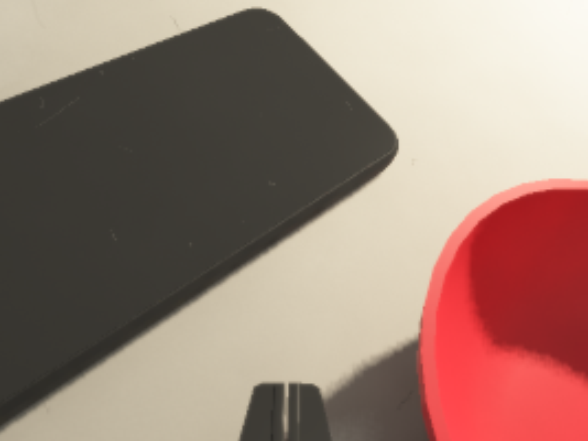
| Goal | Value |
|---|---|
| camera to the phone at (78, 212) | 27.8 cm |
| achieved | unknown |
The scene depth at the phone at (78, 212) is 15.6 cm.
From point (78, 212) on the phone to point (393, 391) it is 8.6 cm.
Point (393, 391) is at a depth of 16.4 cm.
